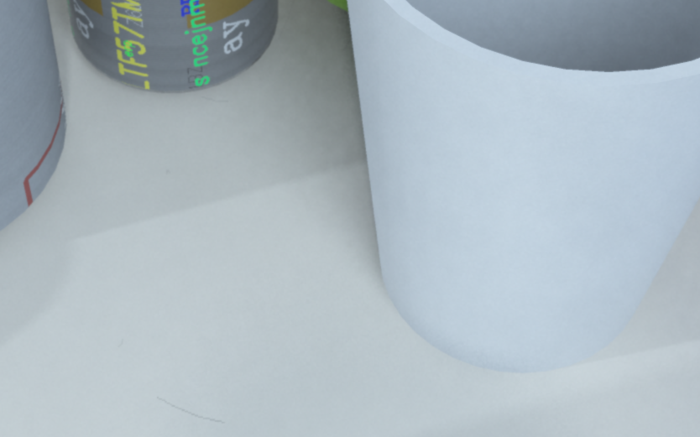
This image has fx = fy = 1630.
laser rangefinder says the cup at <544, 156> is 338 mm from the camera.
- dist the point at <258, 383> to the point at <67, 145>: 98 mm
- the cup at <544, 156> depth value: 338 mm
